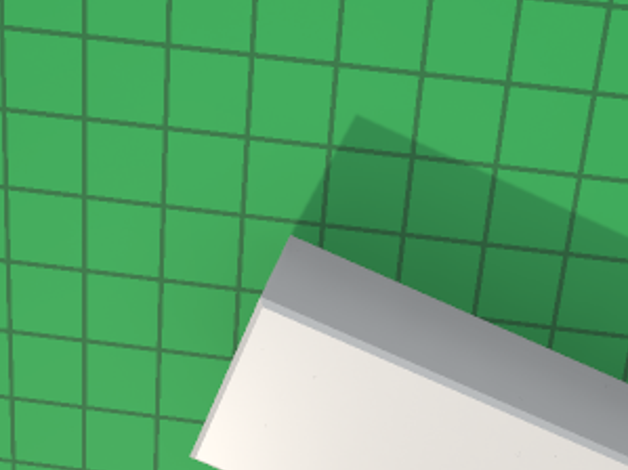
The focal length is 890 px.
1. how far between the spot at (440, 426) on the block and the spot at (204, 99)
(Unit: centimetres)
approx 8.9 cm
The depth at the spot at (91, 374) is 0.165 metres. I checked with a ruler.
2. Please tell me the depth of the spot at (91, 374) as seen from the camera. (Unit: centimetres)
16.5 cm from the camera.
